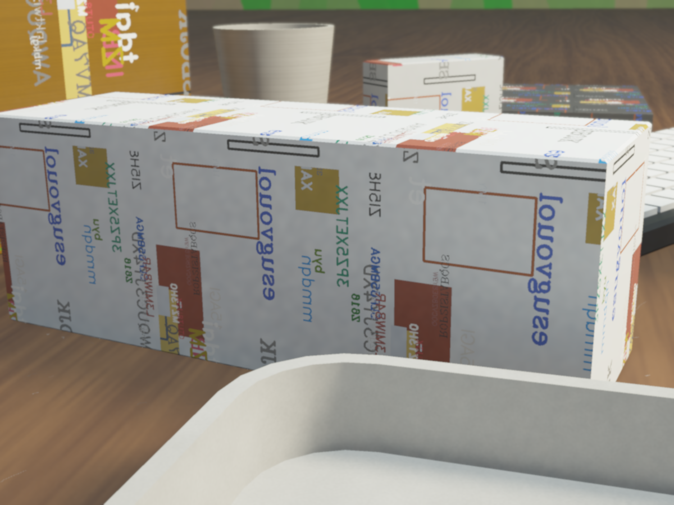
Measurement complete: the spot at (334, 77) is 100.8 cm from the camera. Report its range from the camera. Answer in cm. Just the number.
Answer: 100.8
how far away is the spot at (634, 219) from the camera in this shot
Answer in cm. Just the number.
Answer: 23.7
